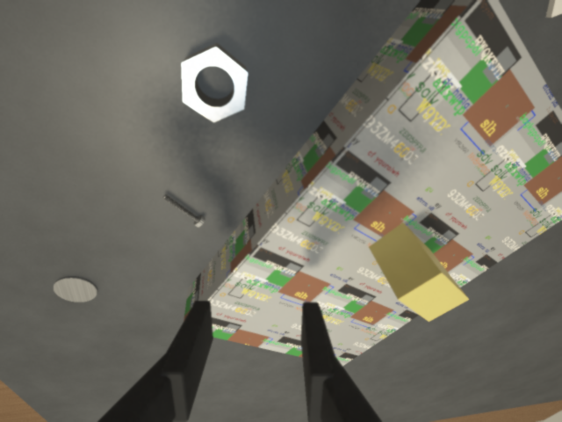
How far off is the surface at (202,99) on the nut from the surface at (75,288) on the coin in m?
Approx. 0.161m.

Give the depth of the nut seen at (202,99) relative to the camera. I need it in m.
Approx. 0.123m.

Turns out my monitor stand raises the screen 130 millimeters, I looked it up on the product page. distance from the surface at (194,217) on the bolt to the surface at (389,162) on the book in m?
Approx. 0.111m.

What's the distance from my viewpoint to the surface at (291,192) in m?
Approx. 0.143m.

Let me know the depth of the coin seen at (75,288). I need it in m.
Approx. 0.192m.

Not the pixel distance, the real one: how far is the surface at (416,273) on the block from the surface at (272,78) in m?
Approx. 0.114m.

